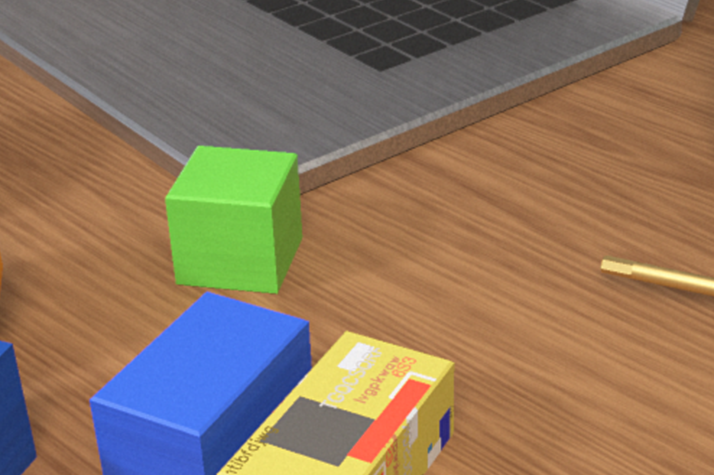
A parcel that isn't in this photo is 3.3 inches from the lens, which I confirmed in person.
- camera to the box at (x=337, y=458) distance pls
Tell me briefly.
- Estimated at 13.4 inches.
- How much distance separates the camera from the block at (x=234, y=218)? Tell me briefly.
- 17.1 inches from the camera.
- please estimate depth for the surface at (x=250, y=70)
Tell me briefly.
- Roughly 22 inches.
